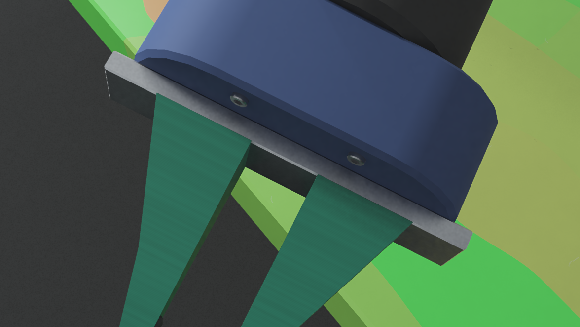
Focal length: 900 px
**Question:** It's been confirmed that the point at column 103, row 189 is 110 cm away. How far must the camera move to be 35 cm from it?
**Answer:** 75 cm

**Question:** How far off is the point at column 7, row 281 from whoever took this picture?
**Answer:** approx. 102.1 cm

